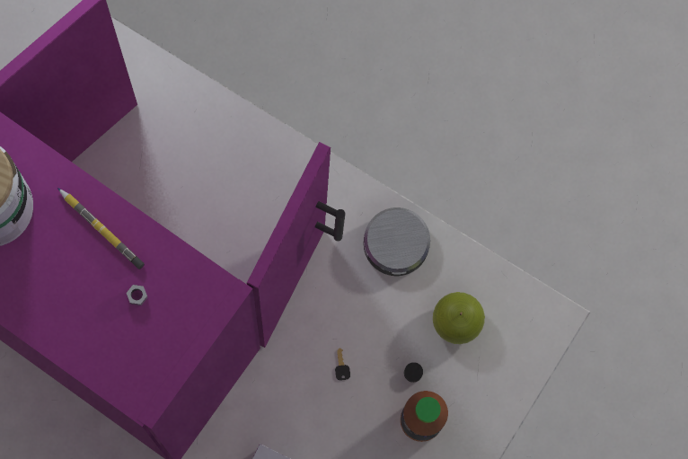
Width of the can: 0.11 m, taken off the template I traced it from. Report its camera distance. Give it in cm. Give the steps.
Actual size = 11.0 cm, as given
Opposite edges: (364, 241), (429, 241)
Size in the image = 429 - 364 = 65 px
Focal length ≈ 1940 px
Distance = focal length · actual size / size in the image = 1940 · 11.0 / 65 = 328.3 cm
